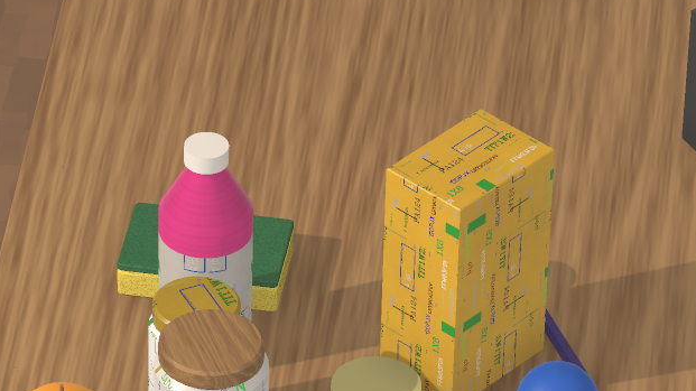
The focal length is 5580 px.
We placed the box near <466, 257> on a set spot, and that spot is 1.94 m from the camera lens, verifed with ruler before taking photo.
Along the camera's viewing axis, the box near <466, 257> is 1.94 m out.
